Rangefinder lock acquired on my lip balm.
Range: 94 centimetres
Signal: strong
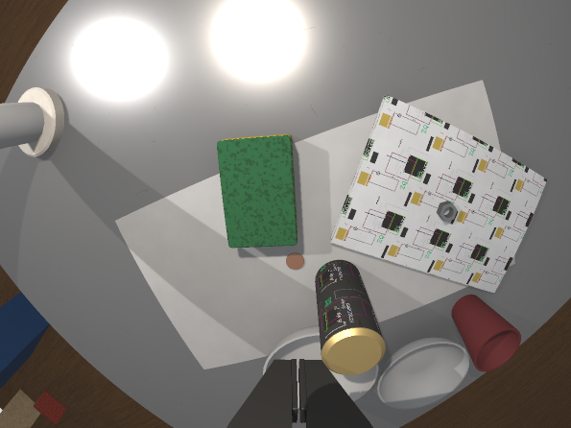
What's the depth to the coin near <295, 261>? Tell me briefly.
The coin near <295, 261> is at a depth of 35 centimetres.
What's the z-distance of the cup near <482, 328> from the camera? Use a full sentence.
The camera is separated from the cup near <482, 328> by 29 centimetres.
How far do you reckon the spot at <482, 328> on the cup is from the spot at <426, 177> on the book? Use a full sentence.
The spot at <482, 328> on the cup and the spot at <426, 177> on the book are 18 centimetres apart.
